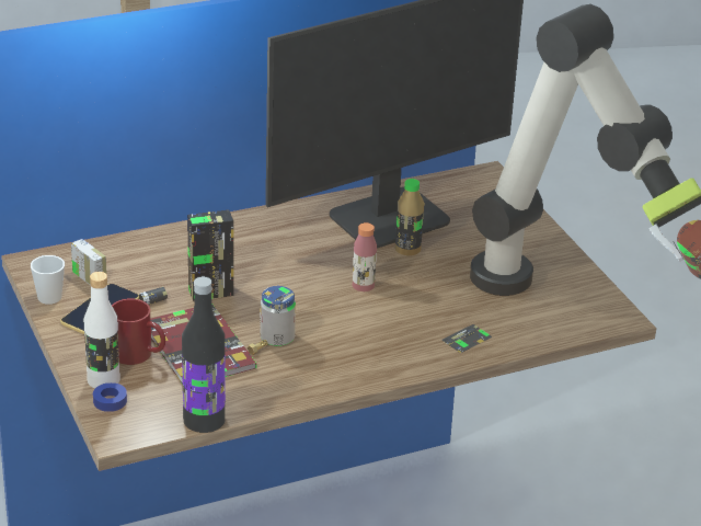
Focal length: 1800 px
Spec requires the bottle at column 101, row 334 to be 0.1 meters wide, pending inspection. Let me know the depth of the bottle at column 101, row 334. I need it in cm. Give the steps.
Actual span ≈ 5.9 cm
Edges: (84, 330), (117, 328)
Span in the image = sqrt((117 - 84)^2 + (330 - 328)^2) = 33 px
Distance from the camera = focal length * actual span / span in the image = 1800 * 5.9 / 33 = 321.8 cm
